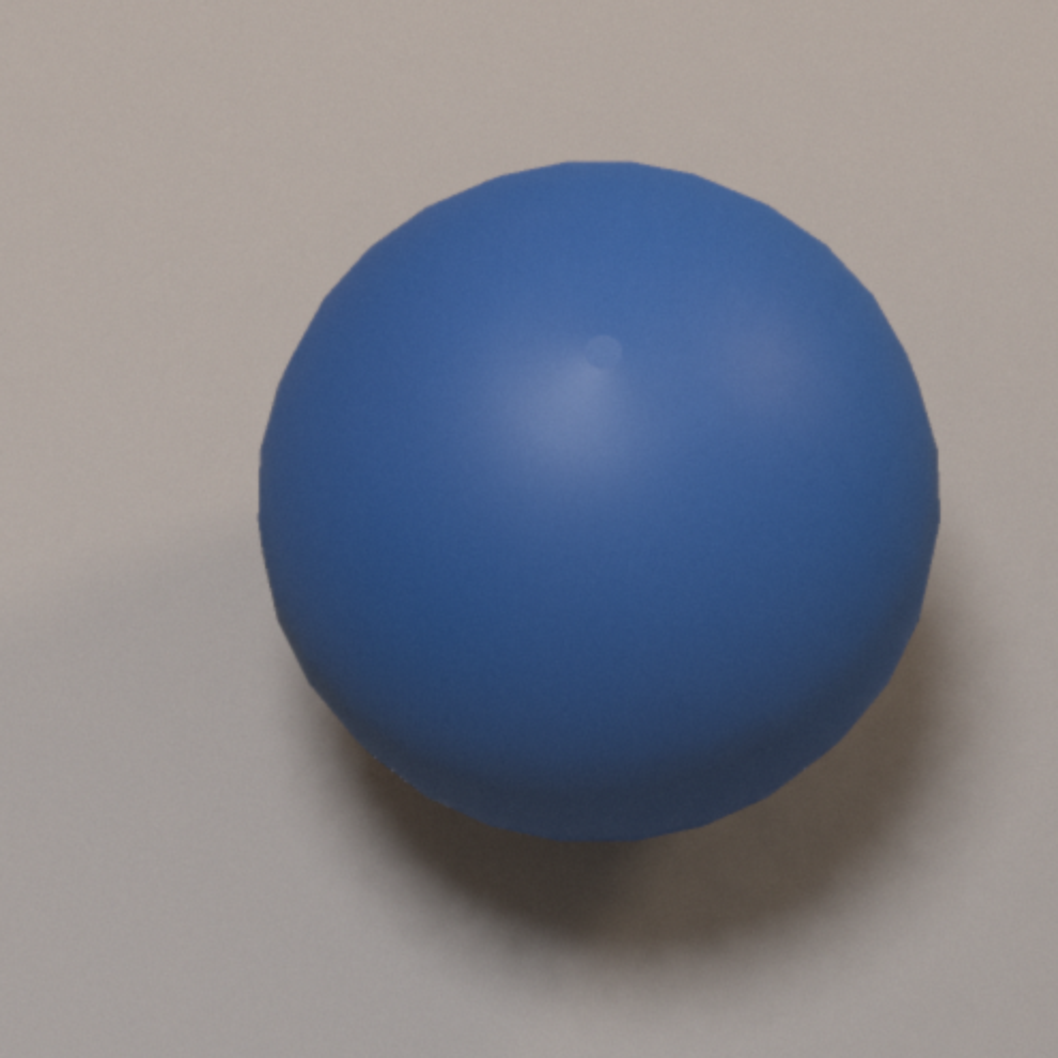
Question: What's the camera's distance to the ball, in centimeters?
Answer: 41.4

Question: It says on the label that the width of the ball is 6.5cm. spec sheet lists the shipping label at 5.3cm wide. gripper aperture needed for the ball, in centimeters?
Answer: 6.5

